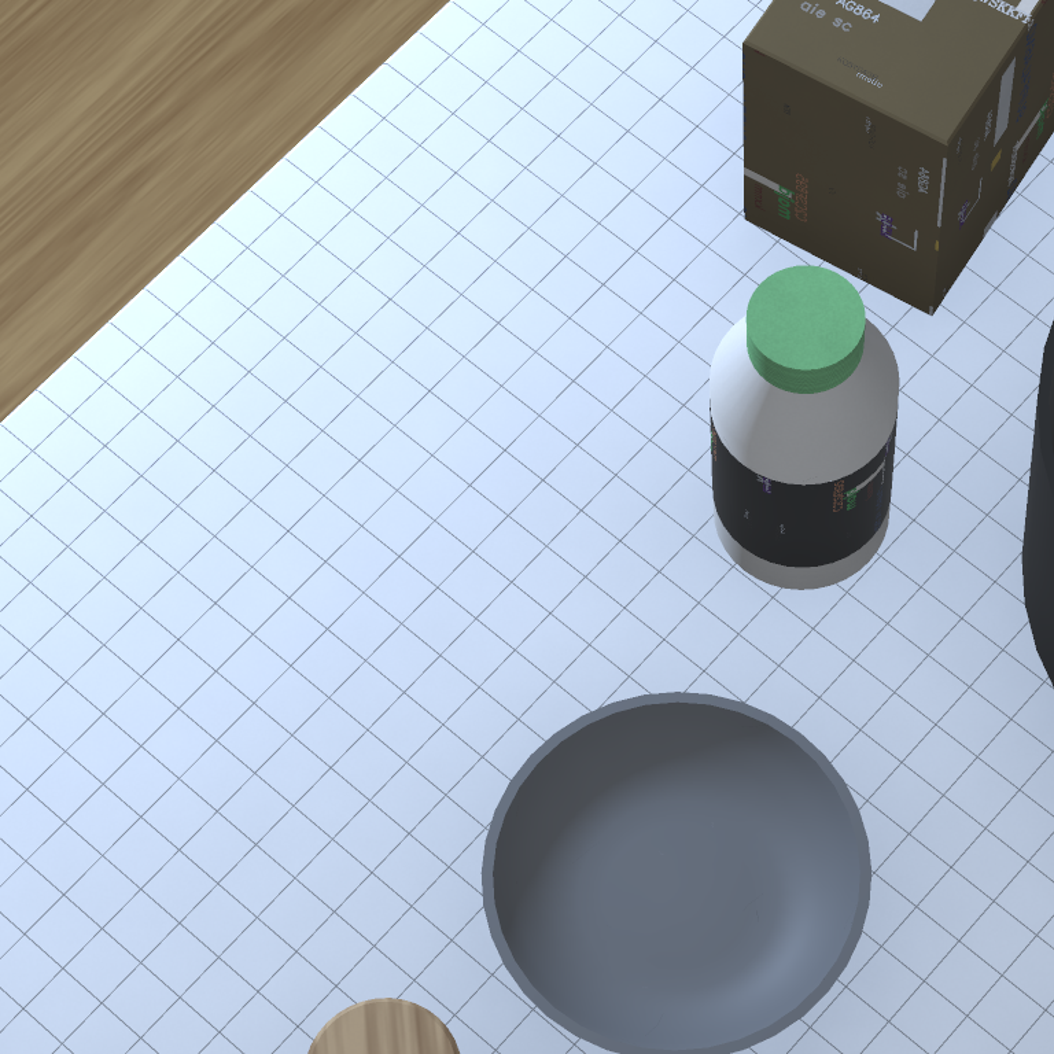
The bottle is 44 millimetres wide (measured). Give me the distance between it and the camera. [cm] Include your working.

Real size = 4.4 cm (as stated)
Endpoints: (711, 427), (895, 427)
Apparent size = 895 − 711 = 184 px
Focal length ≈ 3390 px
Depth = focal length × real size / apparent size = 3390 × 4.4 / 184 = 81.1 cm
